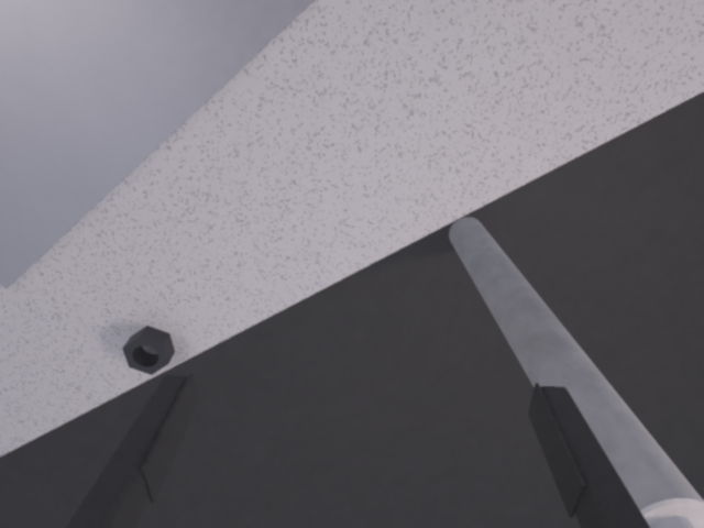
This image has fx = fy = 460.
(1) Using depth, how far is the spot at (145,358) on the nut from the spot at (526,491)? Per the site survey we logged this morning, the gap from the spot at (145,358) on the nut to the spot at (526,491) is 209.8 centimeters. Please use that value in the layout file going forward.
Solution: I'll go with the given 209.8 centimeters.
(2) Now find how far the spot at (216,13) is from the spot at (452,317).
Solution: Straight line: 145.8 centimeters.
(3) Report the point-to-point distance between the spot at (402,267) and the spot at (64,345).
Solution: I get 120.6 centimeters.
